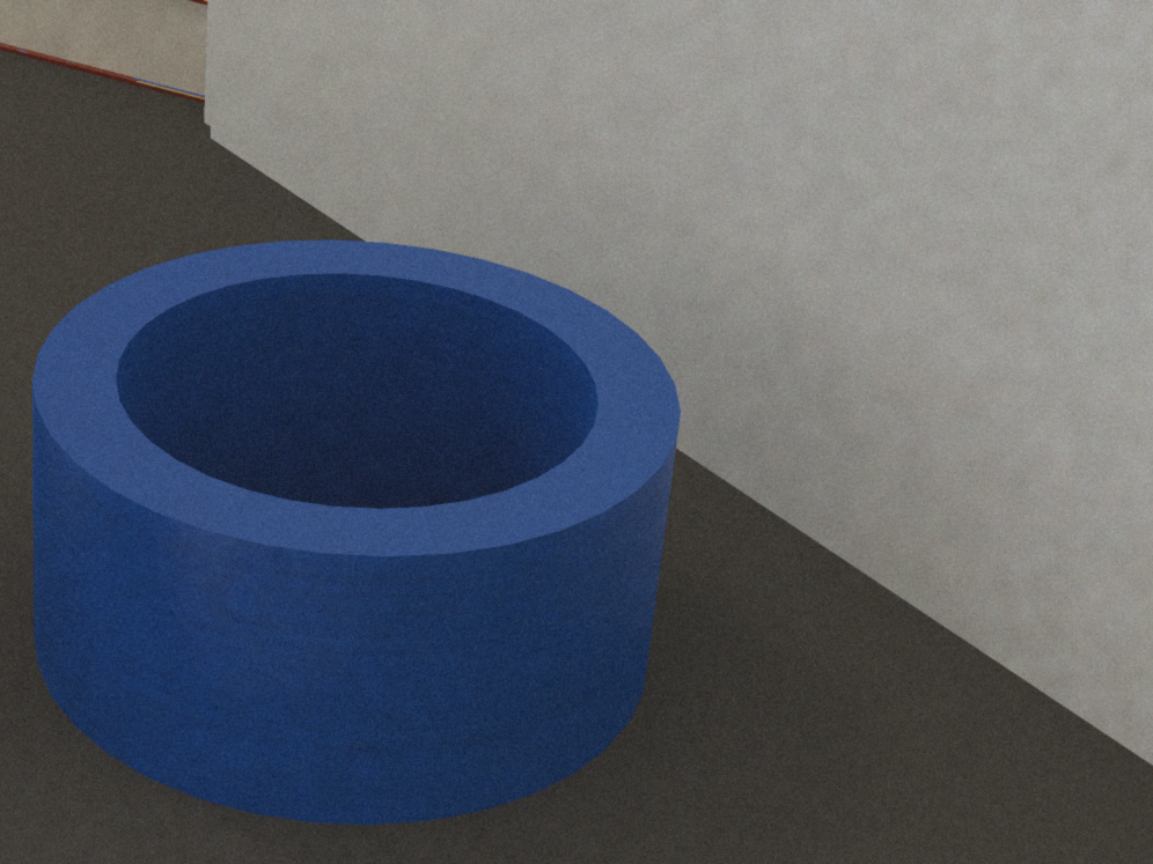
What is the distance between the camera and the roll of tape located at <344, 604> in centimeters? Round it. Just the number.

39

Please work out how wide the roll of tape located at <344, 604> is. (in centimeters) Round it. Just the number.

10

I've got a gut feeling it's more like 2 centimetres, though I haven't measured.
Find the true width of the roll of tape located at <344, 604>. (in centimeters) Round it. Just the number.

10

